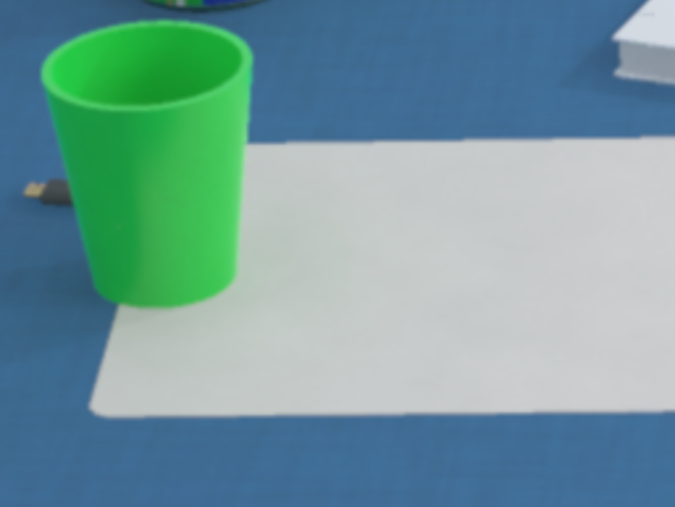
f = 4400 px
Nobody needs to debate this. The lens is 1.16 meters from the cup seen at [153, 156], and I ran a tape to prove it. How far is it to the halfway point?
0.58 meters.
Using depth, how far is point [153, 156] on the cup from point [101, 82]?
0.05 meters.
